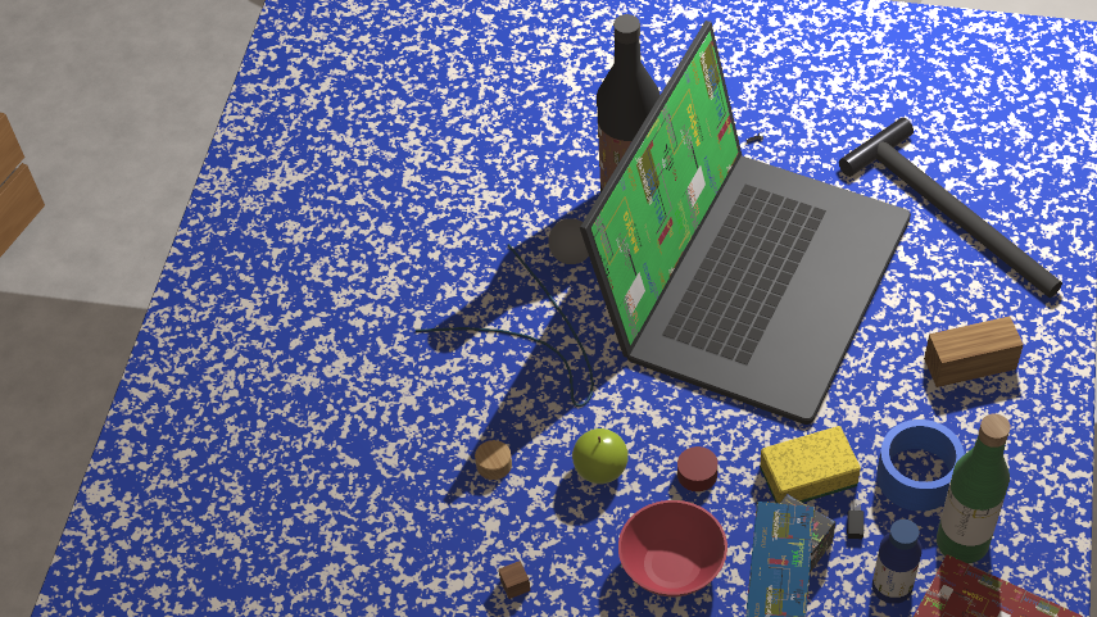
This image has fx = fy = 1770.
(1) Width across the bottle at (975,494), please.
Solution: 0.06 m.
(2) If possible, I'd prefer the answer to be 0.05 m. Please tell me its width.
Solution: 0.06 m.
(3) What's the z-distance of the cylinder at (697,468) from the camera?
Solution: 2.02 m.
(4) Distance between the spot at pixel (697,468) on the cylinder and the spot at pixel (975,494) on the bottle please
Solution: 0.33 m.
